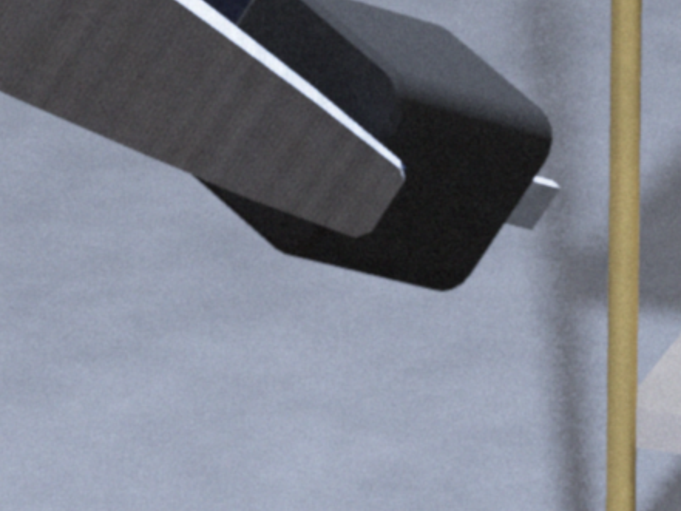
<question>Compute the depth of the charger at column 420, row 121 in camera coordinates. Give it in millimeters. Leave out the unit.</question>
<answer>906</answer>
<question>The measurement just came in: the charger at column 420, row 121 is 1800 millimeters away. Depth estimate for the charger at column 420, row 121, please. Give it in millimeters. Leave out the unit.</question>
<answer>1800</answer>
